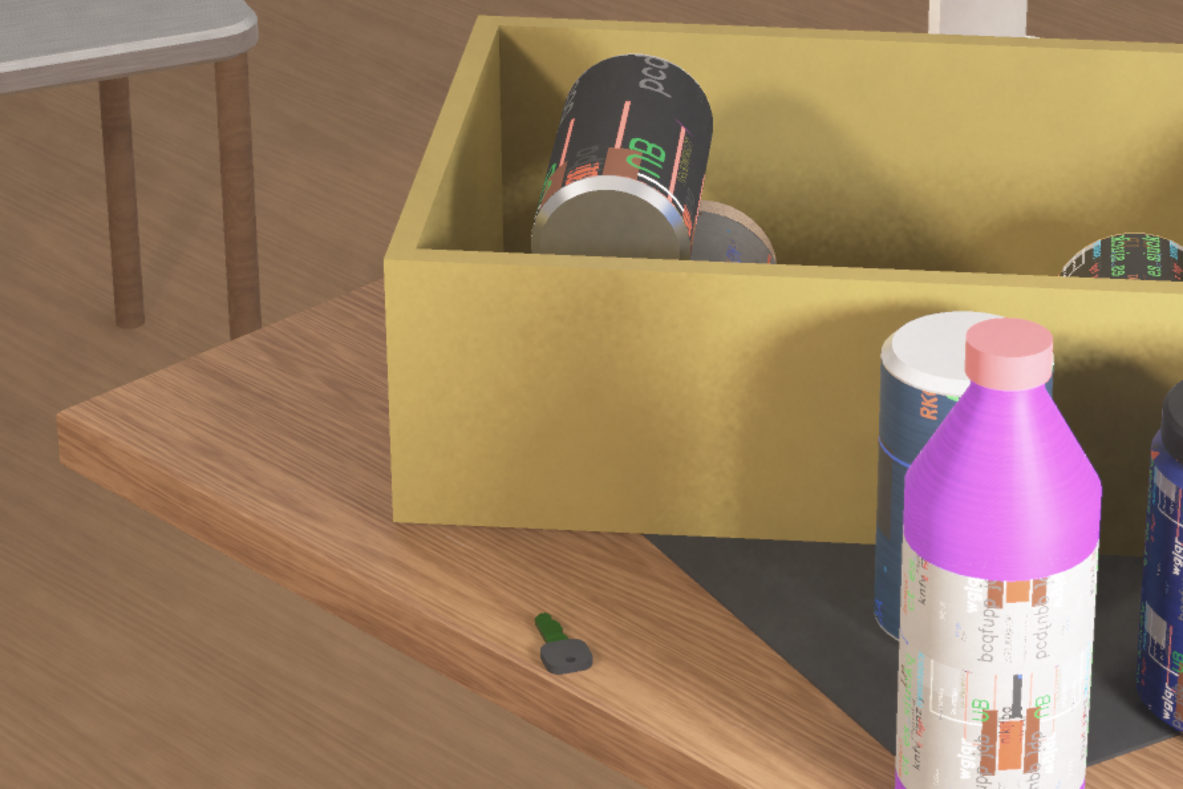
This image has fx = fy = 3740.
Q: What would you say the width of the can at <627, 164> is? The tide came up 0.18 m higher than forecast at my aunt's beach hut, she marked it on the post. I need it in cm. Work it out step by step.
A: Depth ≈ 156.8 cm
Opposite edges: (553, 147), (704, 174)
Span in the image = √((704 − 553)² + (174 − 147)²) = 153 px
Physical span = depth × span in the image ÷ focal length = 156.8 × 153 ÷ 3740 = 6.4 cm
